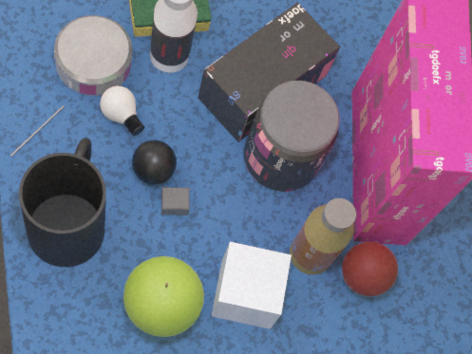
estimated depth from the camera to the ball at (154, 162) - 0.99 m.
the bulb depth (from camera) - 1.02 m.
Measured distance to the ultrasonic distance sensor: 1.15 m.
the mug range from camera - 1.01 m.
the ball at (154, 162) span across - 0.05 m.
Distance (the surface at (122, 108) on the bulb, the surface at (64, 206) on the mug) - 0.12 m.
